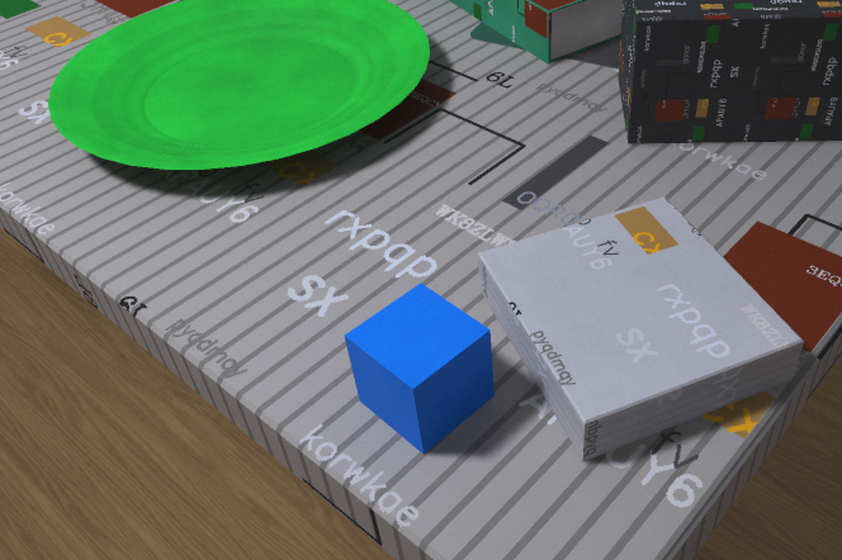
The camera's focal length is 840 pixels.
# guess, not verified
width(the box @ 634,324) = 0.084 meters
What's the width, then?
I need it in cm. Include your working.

Depth ≈ 32.6 cm
Endpoints: (523, 360), (740, 275)
Apparent span = √((740 - 523)² + (360 - 275)²) = 233 px
Actual span = depth × apparent span / focal length = 32.6 × 233 / 840 = 9.0 cm
